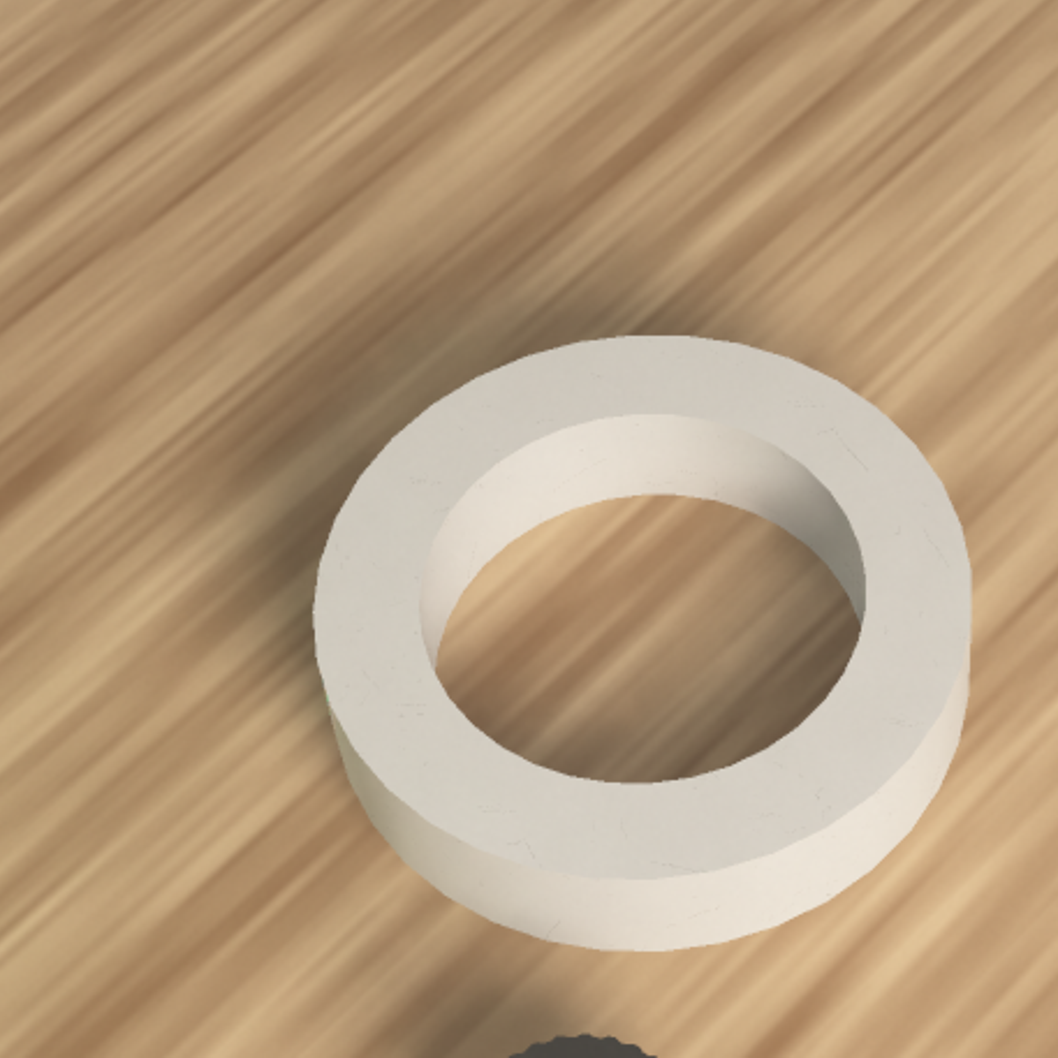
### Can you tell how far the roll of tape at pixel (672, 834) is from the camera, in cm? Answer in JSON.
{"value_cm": 54}

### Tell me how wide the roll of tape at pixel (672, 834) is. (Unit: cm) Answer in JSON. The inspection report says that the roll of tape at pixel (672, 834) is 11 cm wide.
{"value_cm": 11}

